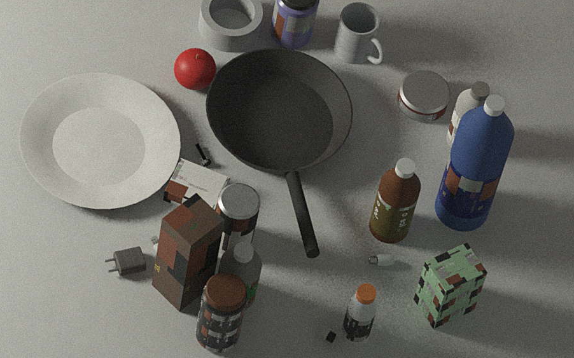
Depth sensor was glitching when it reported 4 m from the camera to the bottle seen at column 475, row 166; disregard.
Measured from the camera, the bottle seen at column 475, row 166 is 4.66 m away.
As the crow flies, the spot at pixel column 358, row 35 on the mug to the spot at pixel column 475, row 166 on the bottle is 0.37 m.
